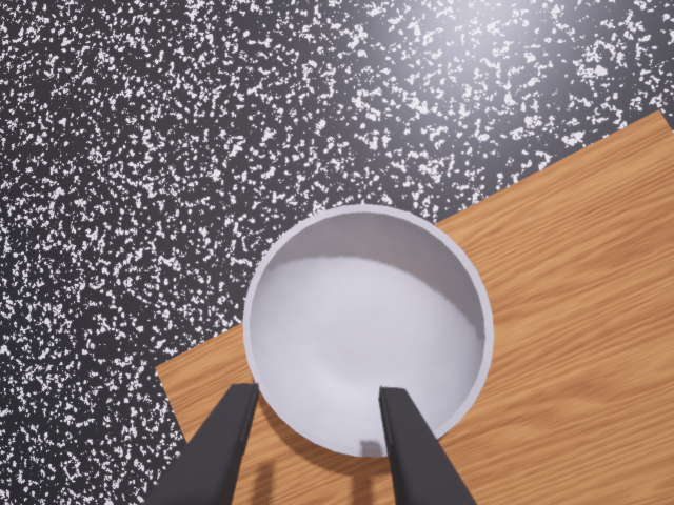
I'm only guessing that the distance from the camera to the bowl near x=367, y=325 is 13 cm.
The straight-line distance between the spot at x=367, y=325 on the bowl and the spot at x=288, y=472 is 8.3 cm.
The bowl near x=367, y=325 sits 16.6 cm from the camera.
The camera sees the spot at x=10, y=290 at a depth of 21 cm.
